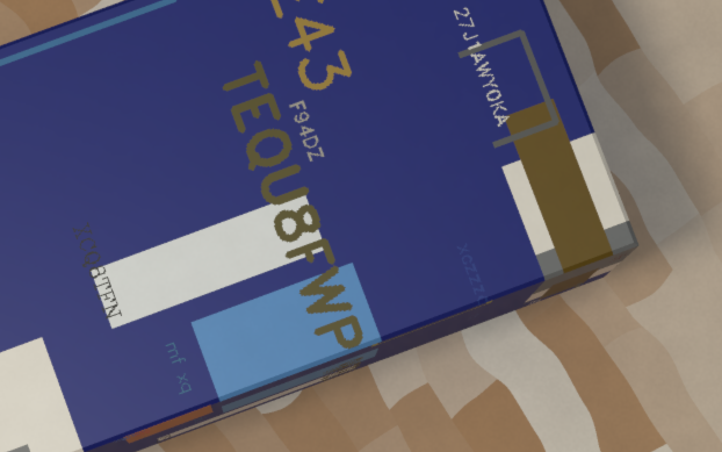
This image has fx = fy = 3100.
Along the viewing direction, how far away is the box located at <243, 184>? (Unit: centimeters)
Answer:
Approximately 56.8 cm
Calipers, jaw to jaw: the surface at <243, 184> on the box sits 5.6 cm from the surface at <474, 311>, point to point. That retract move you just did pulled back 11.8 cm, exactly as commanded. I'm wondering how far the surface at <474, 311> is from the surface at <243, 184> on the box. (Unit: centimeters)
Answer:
5.6 cm
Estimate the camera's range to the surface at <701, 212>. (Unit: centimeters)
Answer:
Approximately 69.4 cm
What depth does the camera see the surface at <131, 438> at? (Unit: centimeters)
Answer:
Approximately 63.1 cm
